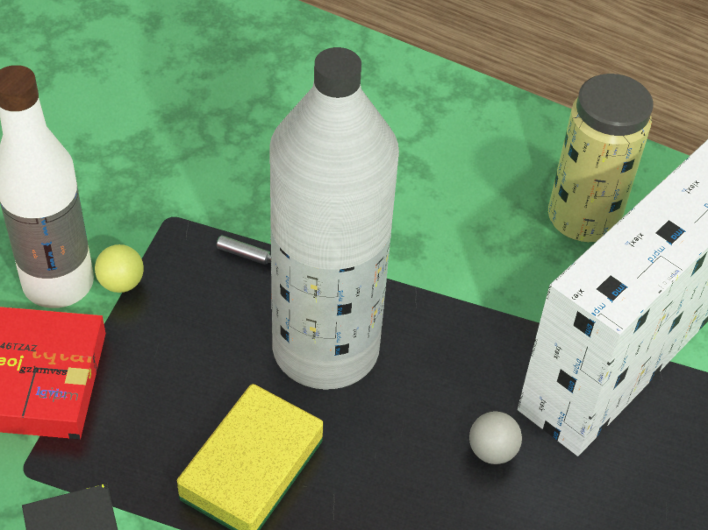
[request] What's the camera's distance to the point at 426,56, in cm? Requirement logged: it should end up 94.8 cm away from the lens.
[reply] 129.2
